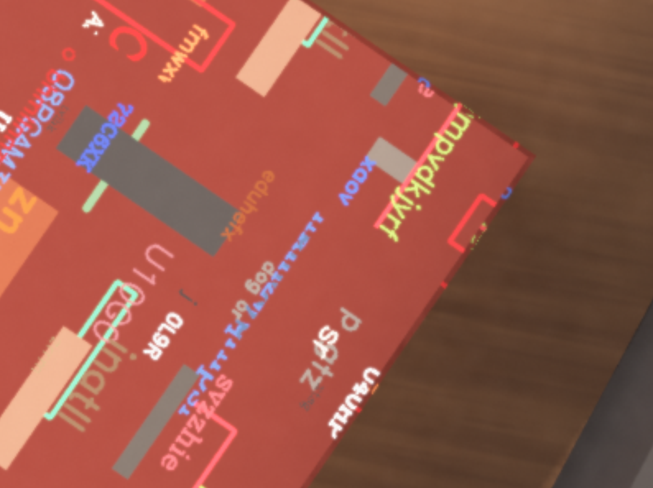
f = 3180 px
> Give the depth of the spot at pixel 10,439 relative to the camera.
41cm
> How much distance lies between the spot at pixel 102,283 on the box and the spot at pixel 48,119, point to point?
2.2cm
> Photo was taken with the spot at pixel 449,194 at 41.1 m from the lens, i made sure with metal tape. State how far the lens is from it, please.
About 41.1cm, going by the photo. Is 41.1 m a typo?
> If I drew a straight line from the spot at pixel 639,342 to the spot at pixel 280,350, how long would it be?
5.2cm
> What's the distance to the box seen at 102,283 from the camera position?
41cm
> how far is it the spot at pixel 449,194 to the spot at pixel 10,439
6.5cm
